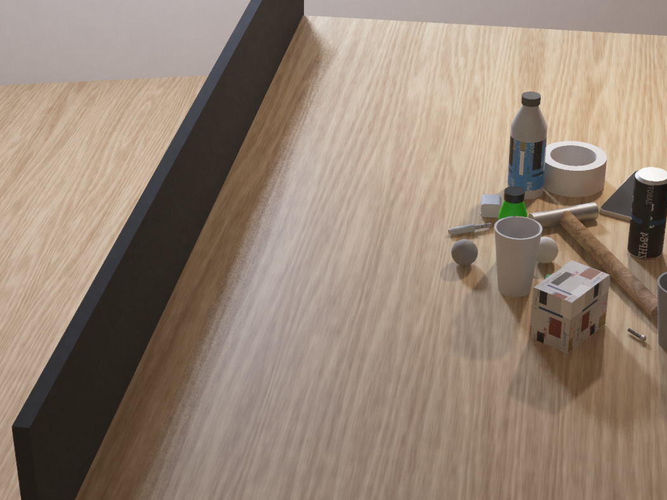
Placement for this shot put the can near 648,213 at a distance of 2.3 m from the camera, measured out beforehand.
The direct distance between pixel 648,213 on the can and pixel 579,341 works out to 0.27 m.
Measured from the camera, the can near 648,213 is 2.3 m away.
